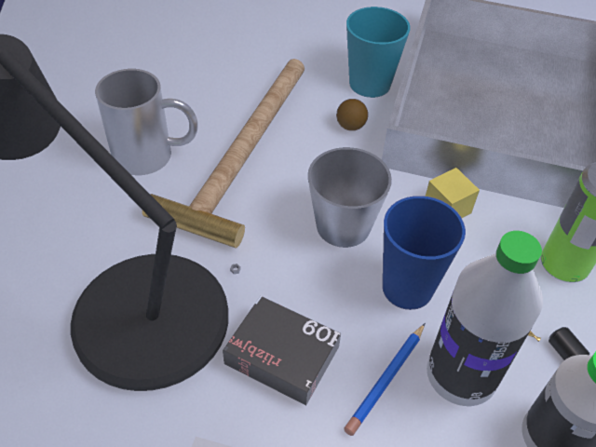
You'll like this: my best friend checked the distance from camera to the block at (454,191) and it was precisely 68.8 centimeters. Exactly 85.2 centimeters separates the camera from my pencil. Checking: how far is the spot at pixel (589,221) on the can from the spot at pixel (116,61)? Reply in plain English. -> I get 59.8 centimeters.
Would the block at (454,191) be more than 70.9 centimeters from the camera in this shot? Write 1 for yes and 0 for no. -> 0
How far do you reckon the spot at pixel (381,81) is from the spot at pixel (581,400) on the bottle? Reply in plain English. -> It comes to 46.1 centimeters.
